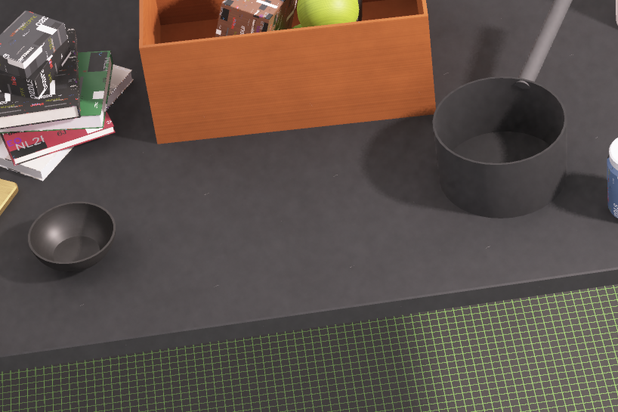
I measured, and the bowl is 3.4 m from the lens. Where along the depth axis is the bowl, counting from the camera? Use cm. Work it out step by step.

Depth ≈ 340.0 cm (given)
No estimate is needed, so the answer is 340.0 cm.
